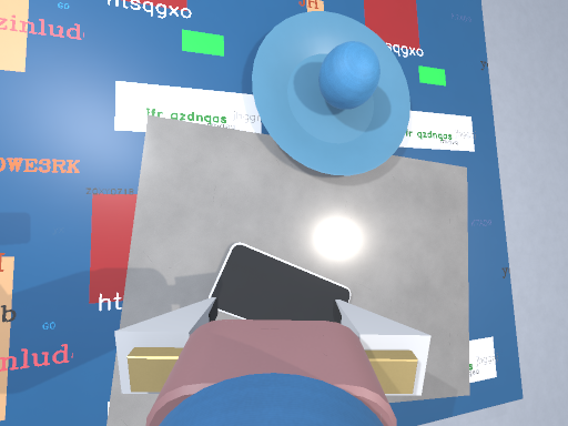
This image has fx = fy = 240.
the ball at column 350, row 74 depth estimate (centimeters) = 24
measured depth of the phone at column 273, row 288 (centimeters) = 26
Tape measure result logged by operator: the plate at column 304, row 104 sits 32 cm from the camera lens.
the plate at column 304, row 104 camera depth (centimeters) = 32
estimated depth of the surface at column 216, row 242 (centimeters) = 28
